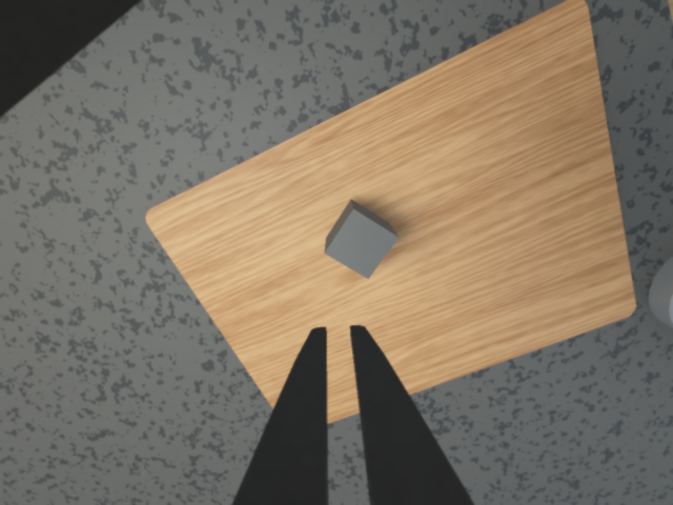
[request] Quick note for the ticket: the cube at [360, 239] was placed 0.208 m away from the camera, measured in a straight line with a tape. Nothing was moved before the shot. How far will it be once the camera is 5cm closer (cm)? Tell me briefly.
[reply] It works out to 15.8cm.
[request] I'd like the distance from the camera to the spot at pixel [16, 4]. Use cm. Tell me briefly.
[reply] That's 45.2cm.
